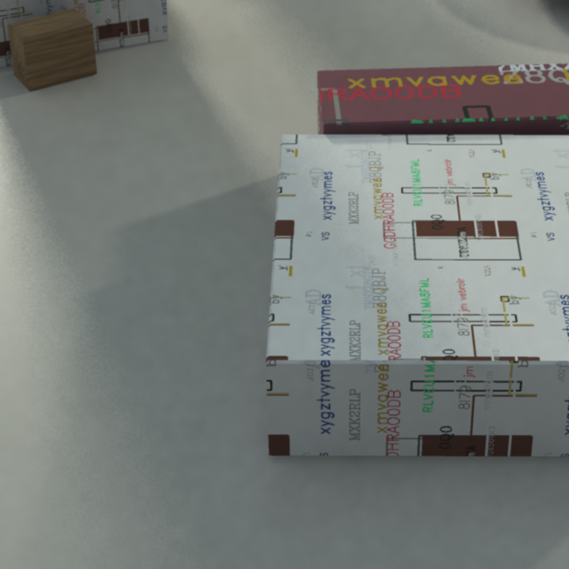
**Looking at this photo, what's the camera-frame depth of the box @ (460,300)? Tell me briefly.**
Depth: 0.505 meters.

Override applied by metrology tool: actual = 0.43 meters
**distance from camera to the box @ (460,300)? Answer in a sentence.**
The answer is 0.43 meters.

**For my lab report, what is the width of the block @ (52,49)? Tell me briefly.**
0.032 meters

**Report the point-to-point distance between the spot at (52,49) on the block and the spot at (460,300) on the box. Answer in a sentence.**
It comes to 0.239 meters.

